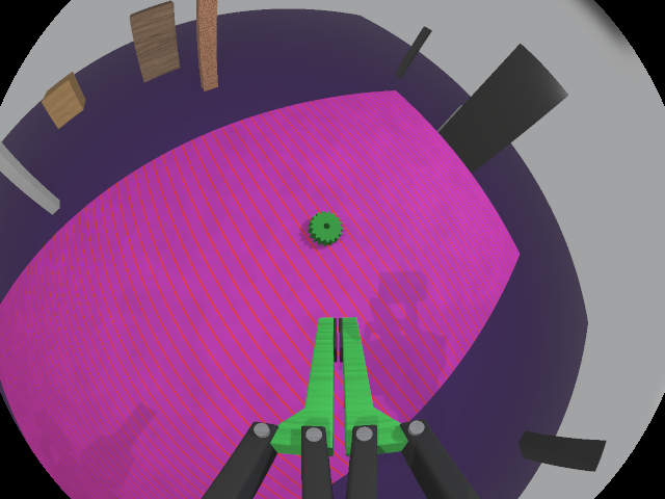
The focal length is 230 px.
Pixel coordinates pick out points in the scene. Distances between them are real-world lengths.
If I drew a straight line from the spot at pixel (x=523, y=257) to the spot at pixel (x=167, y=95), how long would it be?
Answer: 384 cm
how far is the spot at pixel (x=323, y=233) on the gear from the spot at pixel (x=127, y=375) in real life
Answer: 37 cm
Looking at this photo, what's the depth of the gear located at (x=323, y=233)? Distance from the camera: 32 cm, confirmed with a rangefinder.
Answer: 32 cm
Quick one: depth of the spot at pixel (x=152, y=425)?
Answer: 17 cm
